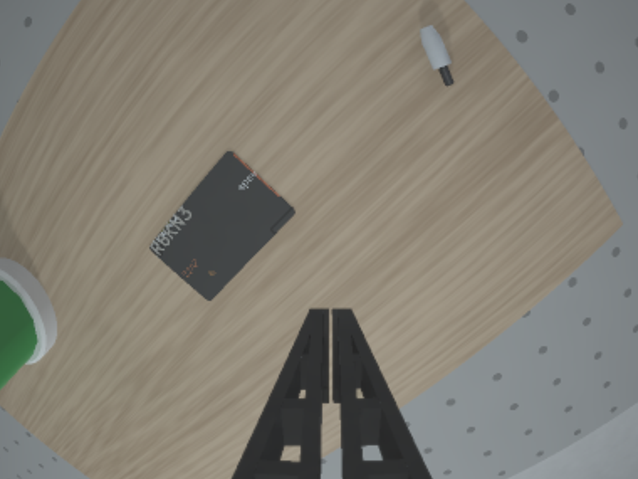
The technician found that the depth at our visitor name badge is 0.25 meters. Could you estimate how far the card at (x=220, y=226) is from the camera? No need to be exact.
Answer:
0.25 meters.
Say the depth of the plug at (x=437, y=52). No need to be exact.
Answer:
0.2 meters.
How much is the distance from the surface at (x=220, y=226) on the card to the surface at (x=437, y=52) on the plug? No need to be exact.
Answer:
0.16 meters.
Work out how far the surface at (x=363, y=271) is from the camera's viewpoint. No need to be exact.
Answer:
0.25 meters.
